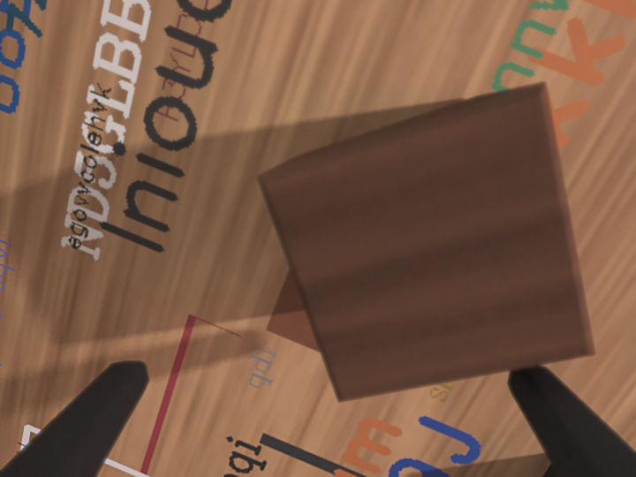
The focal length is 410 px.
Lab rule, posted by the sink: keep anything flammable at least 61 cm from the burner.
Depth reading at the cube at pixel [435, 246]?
6.4 cm
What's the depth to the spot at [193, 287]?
12.3 cm
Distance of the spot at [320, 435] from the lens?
13.2 cm
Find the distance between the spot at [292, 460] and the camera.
13.6 cm
